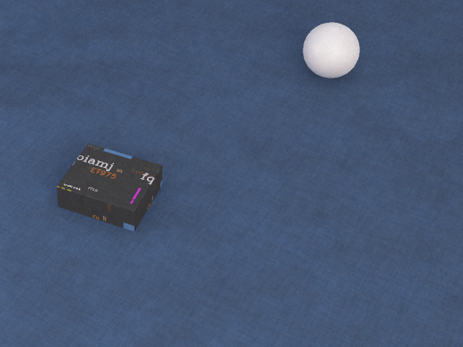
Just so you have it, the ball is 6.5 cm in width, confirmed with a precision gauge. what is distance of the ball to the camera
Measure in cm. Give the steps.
Actual size ≈ 6.5 cm (your figure)
Edge pixels: (311, 30), (350, 69)
Size in pixels = √((350 - 311)² + (69 - 30)²) = 55 px
Focal length ≈ 910 px
Distance from the camera = focal length · actual size / size in pixels = 910 · 6.5 / 55 = 107.5 cm
